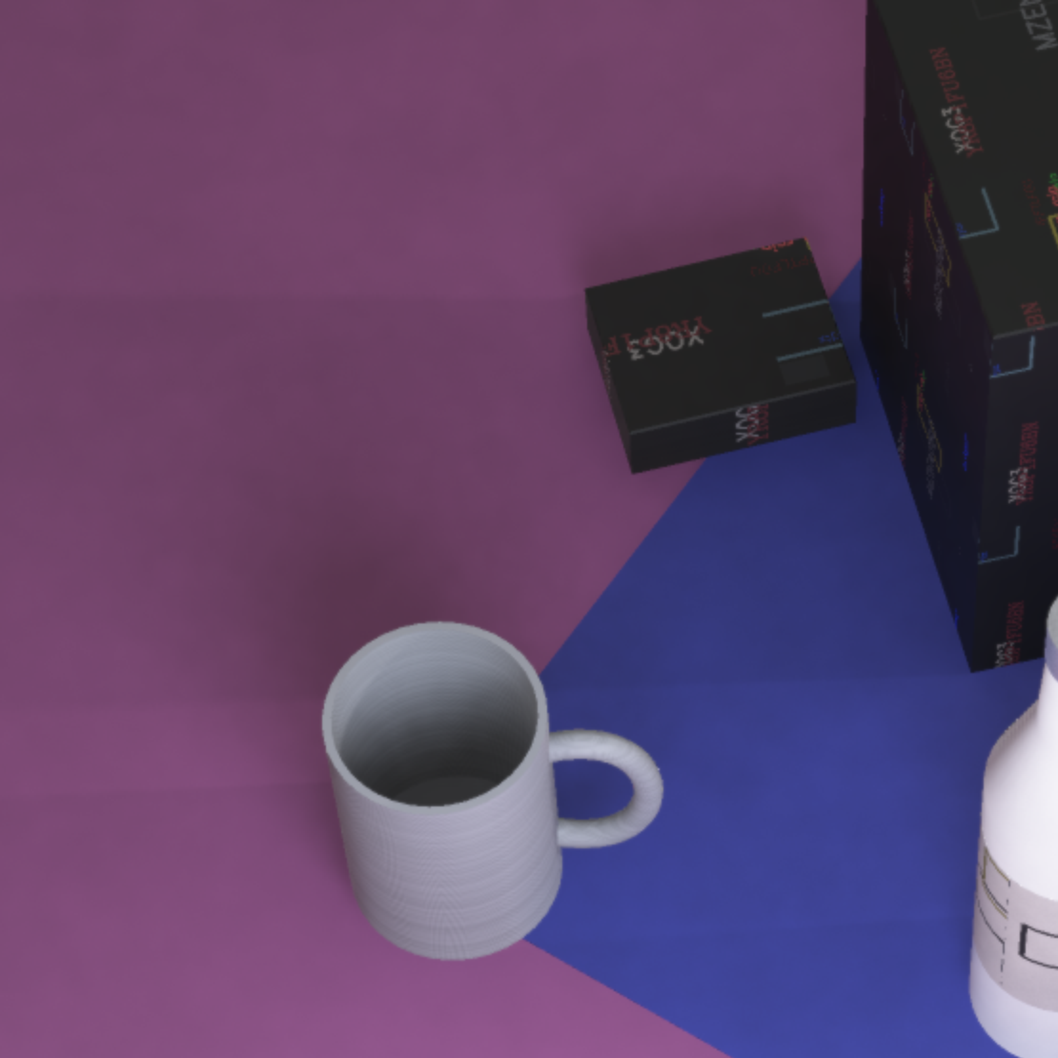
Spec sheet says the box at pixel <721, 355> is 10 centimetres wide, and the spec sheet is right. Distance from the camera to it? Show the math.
Actual size = 10.0 cm (given)
Edges: (605, 382), (838, 328)
Size in the image = √((838 − 605)² + (382 − 328)²) = 239 px
Focal length ≈ 4180 px
Depth = focal length × actual size ÷ size in the image = 4180 × 10.0 ÷ 239 = 174.9 cm
